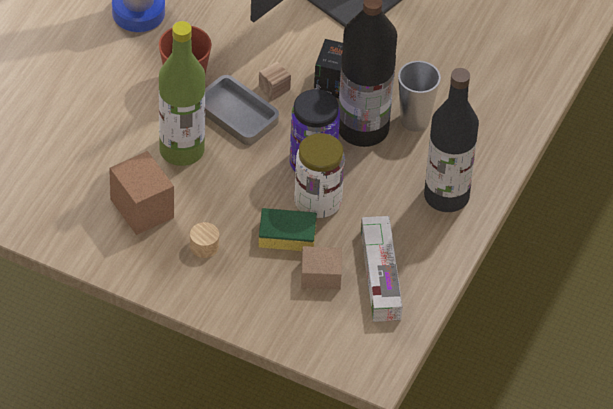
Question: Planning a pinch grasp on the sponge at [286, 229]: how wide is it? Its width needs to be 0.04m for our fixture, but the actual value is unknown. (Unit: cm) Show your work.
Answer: Depth: about 464.7 cm
Edges: (285, 249), (289, 210)
Size in pixels = sqrt((289 - 285)^2 + (249 - 210)^2) = 39 px
Focal length: about 2860 px
True size = depth * size in pixels / focal length = 464.7 * 39 / 2860 = 6.3 cm
